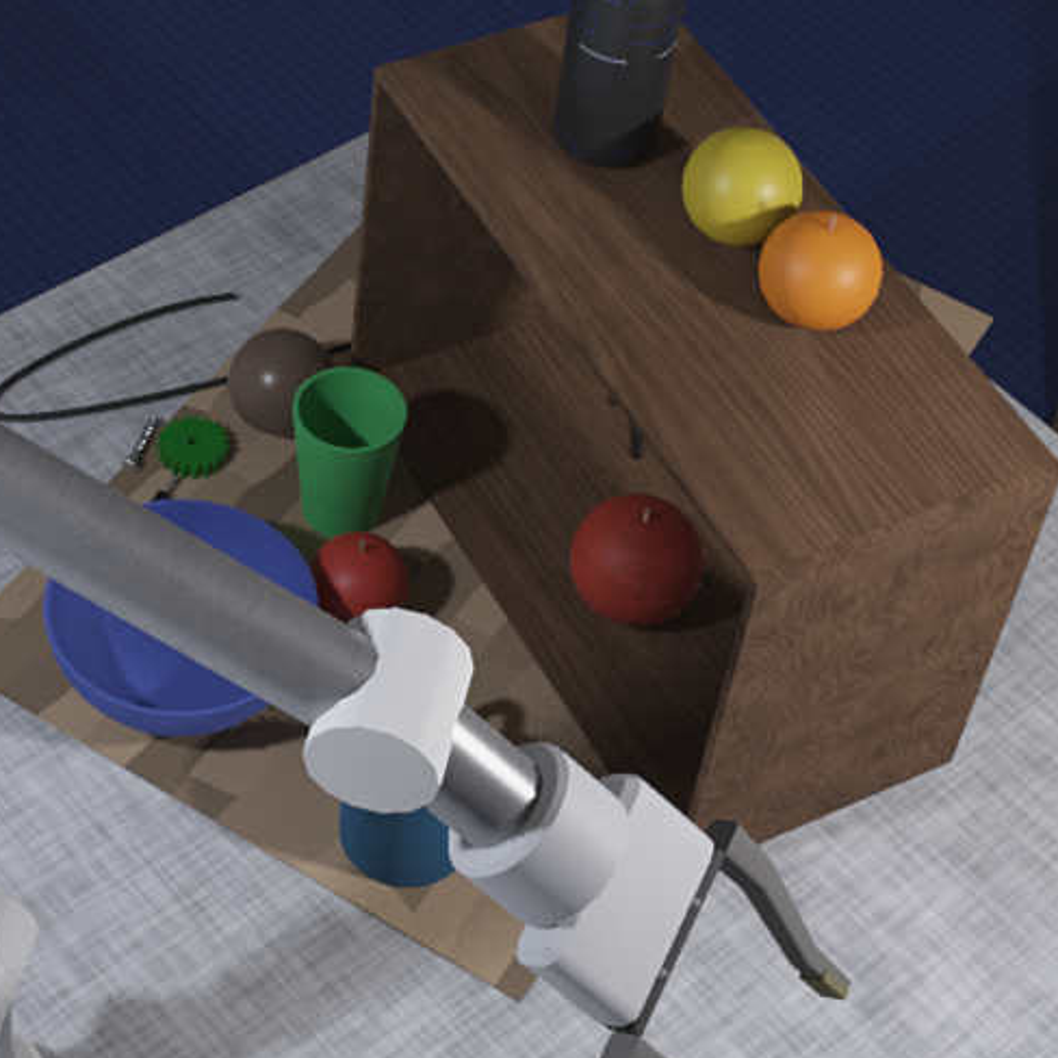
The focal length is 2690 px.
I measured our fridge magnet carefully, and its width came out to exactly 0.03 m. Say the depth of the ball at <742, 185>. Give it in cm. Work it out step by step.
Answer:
Actual size ≈ 6.4 cm
Edge pixels: (699, 227), (782, 144)
Apparent size = √((782 − 699)² + (227 − 144)²) = 117 px
Depth = focal length × actual size / apparent size = 2690 × 6.4 / 117 = 147.1 cm
